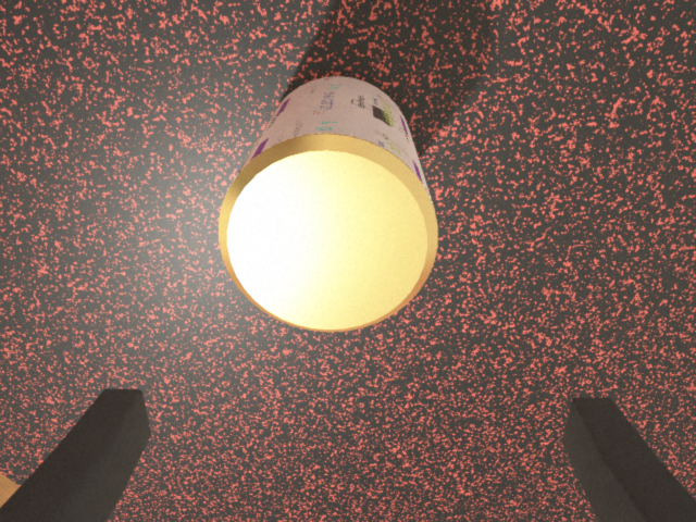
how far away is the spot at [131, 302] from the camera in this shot 12.6 in
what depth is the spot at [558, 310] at 12.5 in
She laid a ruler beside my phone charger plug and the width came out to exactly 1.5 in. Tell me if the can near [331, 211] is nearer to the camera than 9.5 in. yes
